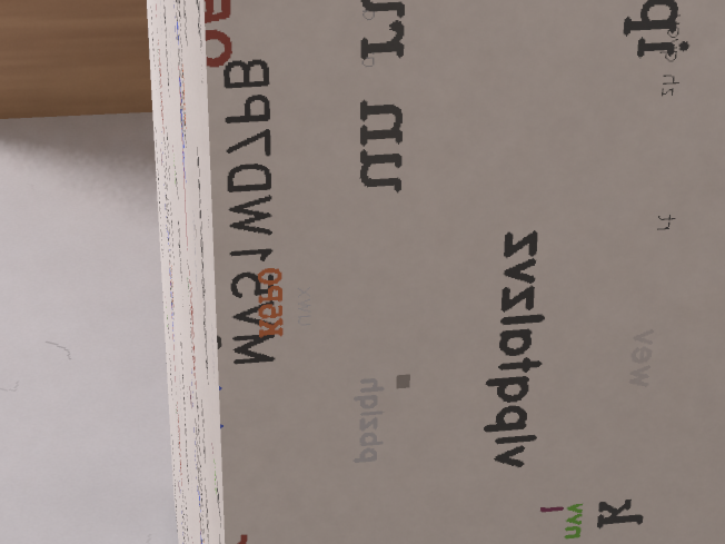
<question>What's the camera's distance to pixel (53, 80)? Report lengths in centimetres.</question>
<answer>51.8</answer>
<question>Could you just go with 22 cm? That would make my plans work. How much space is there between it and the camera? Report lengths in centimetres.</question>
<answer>51.8</answer>
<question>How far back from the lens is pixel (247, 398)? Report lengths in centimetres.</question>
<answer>18.3</answer>
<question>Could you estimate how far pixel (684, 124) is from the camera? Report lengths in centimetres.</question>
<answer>17.5</answer>
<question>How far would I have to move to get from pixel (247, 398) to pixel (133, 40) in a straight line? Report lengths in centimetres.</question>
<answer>34.2</answer>
